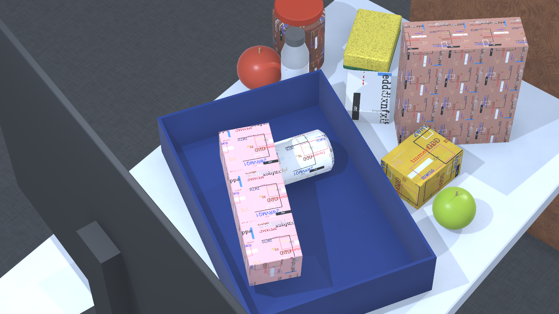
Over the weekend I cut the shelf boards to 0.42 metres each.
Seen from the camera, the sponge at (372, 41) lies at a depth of 1.81 metres.
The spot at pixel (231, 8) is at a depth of 2.88 metres.
